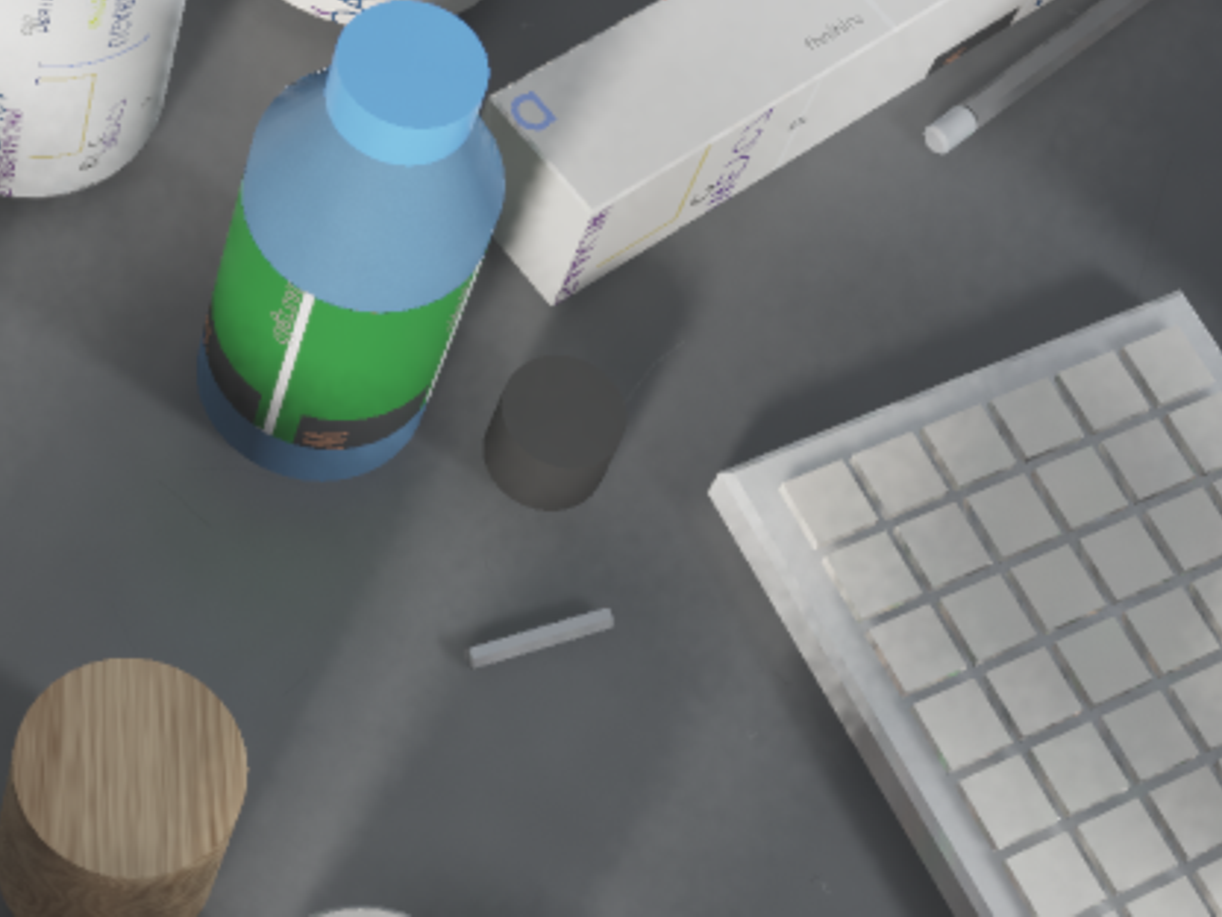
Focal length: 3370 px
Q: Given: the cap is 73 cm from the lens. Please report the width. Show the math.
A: Distance from the camera: about 73.0 cm (from the question)
Opposite edges: (496, 404), (609, 460)
Span in pixels = sqrt((609 - 496)^2 + (460 - 404)^2) = 126 px
Actual span = distance from the camera * span in pixels / focal length = 73.0 * 126 / 3370 = 2.7 cm
